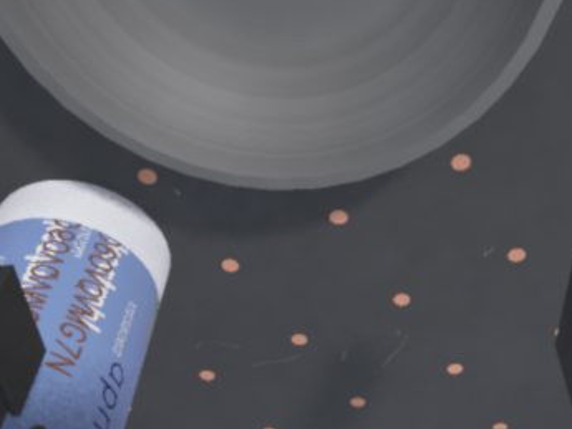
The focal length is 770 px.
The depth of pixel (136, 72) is 6 in.
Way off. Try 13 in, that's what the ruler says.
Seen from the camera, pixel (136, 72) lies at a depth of 13 in.
